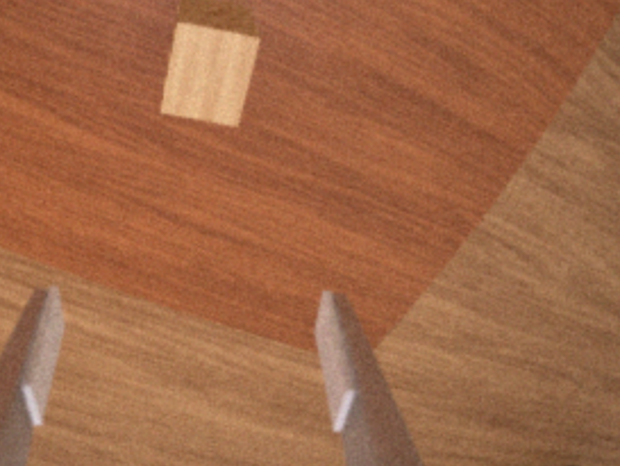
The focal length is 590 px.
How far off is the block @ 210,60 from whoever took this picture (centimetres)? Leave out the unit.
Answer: 25.9
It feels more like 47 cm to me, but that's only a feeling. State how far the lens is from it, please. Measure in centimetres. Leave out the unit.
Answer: 25.9
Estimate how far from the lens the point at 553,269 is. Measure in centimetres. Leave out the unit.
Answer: 139.2
